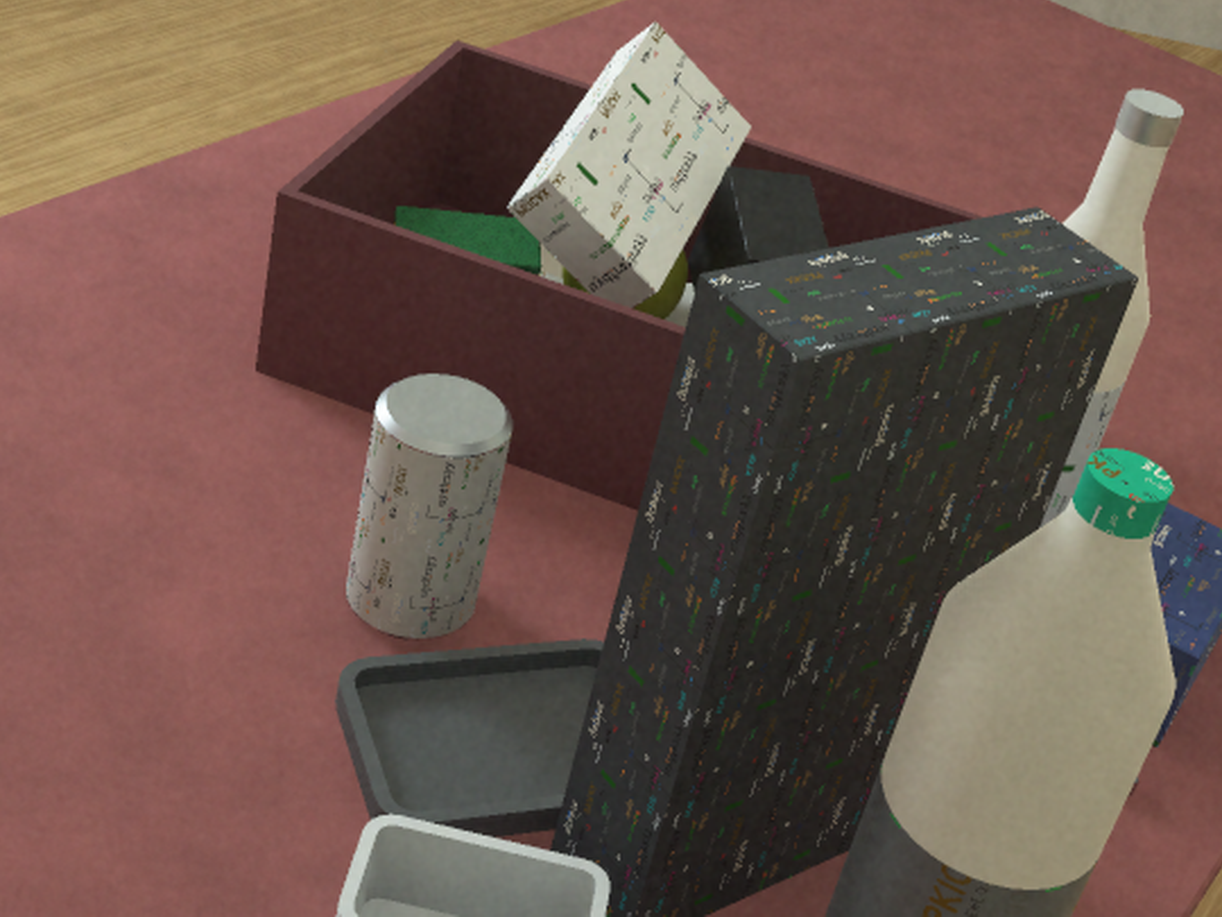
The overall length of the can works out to 0.133 m.
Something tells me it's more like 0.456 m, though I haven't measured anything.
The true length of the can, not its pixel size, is 0.133 m.
